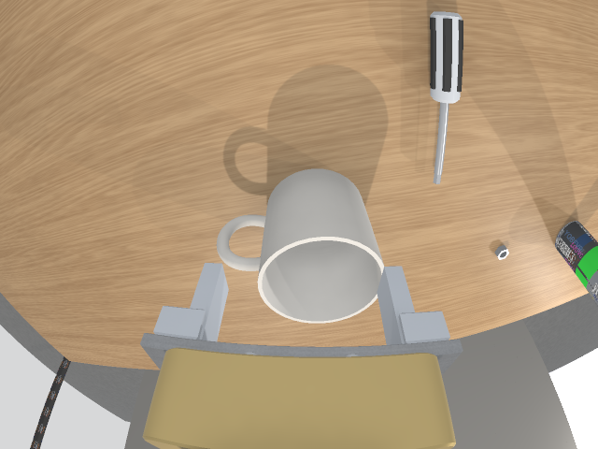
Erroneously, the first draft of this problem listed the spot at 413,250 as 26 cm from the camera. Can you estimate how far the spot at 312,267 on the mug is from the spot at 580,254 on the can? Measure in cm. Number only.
34.4
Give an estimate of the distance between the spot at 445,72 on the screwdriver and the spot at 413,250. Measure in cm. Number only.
19.4
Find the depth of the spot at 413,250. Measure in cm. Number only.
31.6
